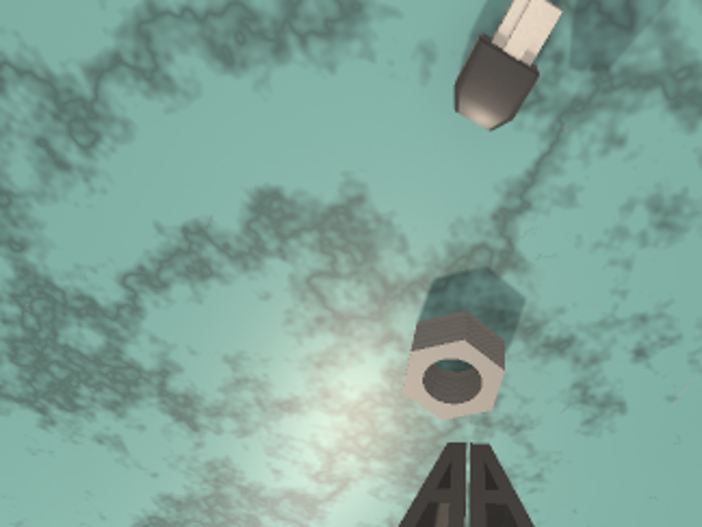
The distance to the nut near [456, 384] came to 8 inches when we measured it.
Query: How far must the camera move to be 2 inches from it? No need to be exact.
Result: 6 inches
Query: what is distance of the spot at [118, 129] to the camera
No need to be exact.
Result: 8 inches
